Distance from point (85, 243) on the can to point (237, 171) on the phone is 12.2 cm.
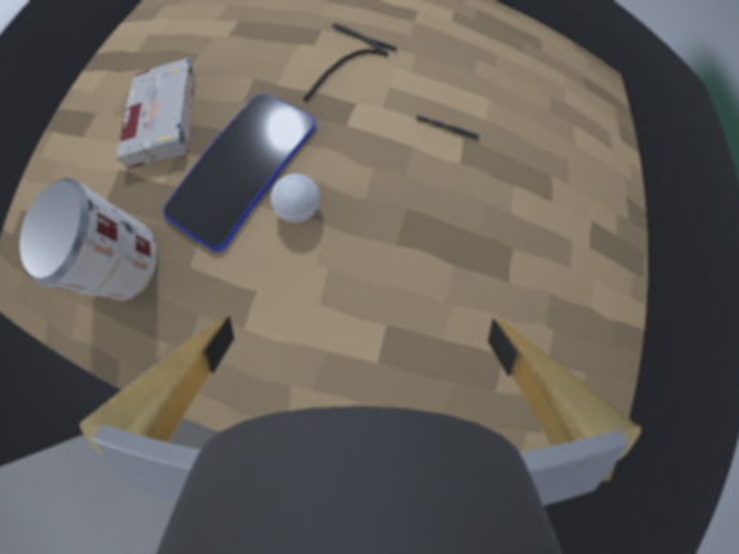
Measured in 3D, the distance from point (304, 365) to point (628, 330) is 30.5 cm.
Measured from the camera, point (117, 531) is 21.6 cm away.
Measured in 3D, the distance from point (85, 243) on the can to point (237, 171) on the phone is 12.2 cm.
